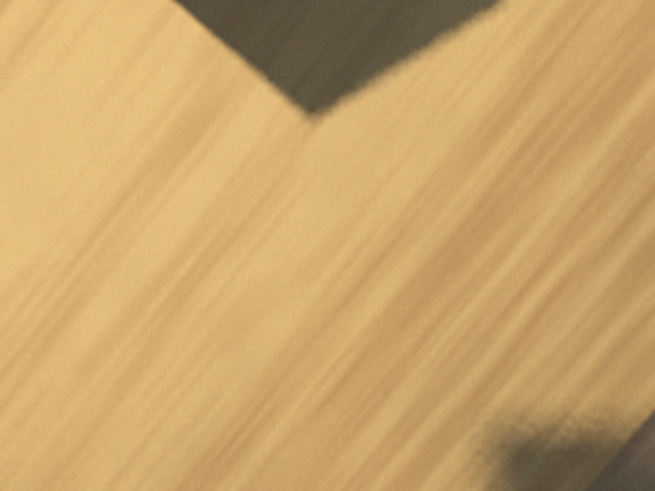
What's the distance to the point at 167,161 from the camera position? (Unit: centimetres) 24 centimeters
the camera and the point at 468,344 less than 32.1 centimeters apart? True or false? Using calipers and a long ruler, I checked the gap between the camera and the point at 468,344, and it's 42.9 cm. false
